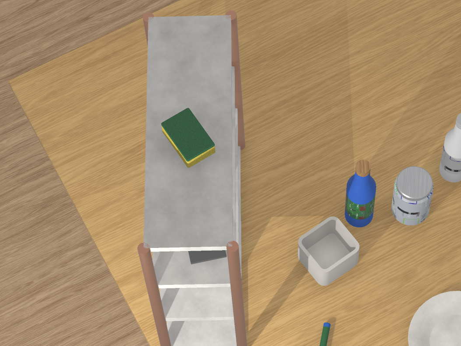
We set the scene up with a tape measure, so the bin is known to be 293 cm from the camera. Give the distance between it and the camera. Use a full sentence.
The camera is separated from the bin by 293 cm.
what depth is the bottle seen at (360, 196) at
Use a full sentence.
The depth of the bottle seen at (360, 196) is 283 cm.
